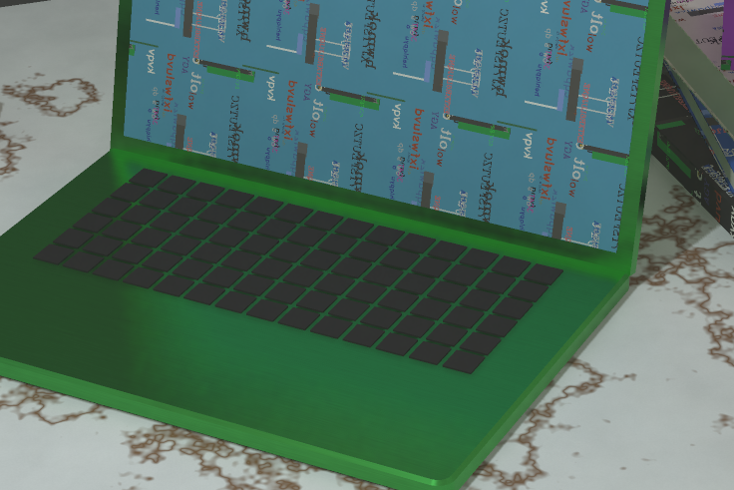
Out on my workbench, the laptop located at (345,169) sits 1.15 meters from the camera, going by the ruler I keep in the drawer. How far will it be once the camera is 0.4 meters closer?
That would be 0.75 meters.

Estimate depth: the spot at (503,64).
That's 1.1 meters.

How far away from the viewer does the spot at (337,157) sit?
1.15 meters.

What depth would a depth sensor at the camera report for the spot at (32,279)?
1.11 meters.

